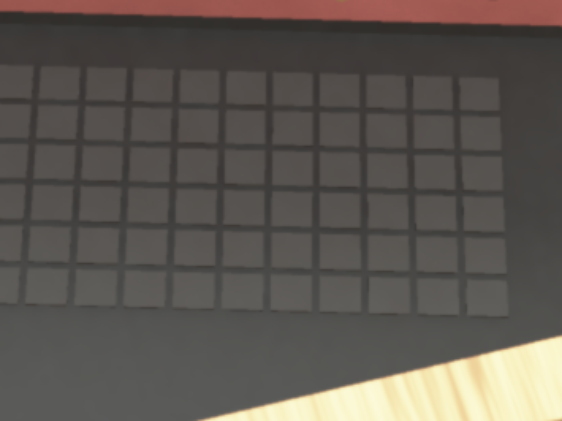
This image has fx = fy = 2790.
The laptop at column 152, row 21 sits 1146 mm from the camera.
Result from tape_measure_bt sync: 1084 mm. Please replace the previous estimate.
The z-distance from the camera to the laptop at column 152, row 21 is 1084 mm.
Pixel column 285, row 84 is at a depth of 1074 mm.
